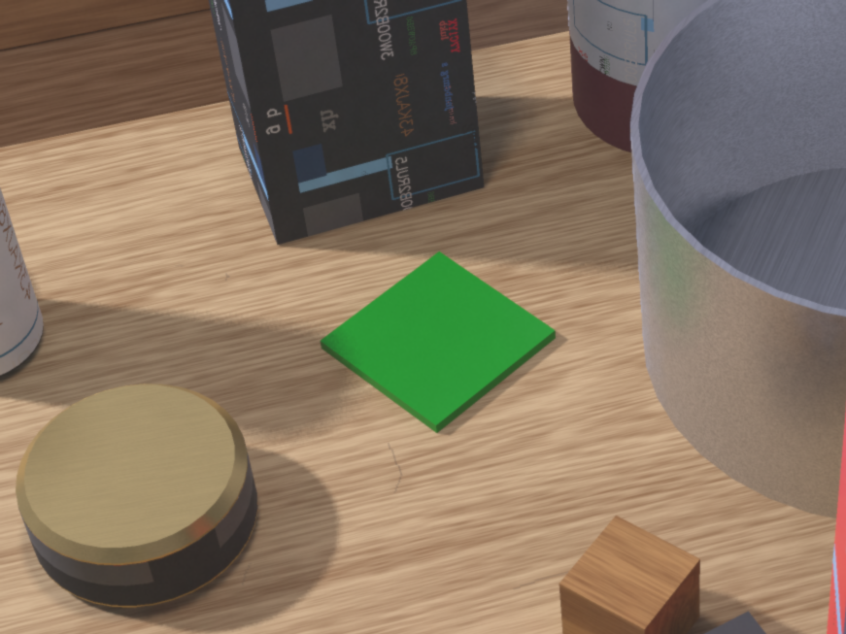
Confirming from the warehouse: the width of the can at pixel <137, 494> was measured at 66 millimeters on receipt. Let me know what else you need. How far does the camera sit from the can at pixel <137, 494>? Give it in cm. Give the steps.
Actual span ≈ 6.6 cm (from the question)
Edges: (24, 523), (250, 467)
Span in pixels = √((250 - 24)² + (523 - 467)²) = 233 px
Focal length ≈ 2210 px
Distance = focal length · actual span / span in pixels = 2210 · 6.6 / 233 = 62.6 cm
